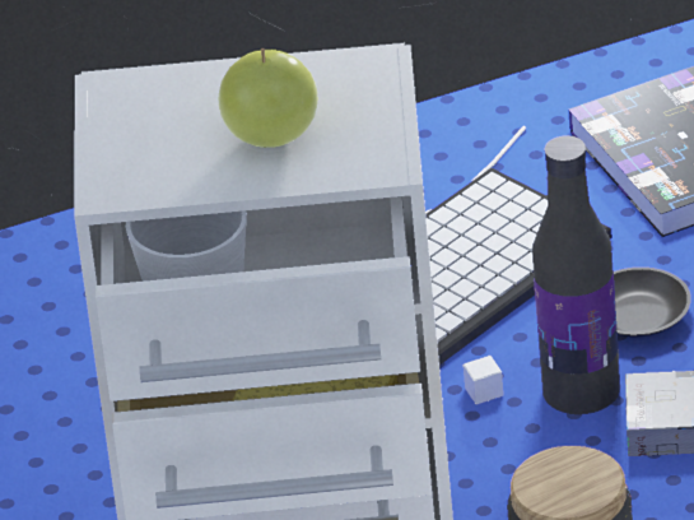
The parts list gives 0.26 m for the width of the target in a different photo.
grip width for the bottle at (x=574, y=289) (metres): 0.06
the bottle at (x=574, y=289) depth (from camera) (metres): 3.66
